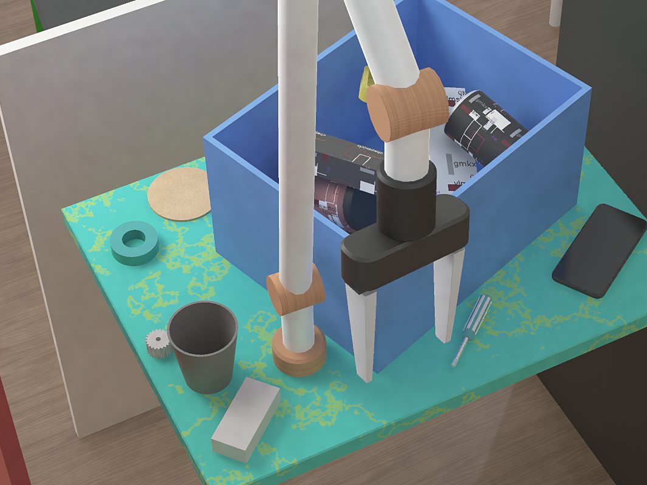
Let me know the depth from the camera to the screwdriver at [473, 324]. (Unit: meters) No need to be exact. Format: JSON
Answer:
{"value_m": 2.2}
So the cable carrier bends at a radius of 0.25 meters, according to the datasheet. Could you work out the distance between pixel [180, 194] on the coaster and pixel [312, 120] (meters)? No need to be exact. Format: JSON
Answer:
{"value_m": 0.6}
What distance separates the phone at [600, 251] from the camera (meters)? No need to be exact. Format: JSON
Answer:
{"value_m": 2.2}
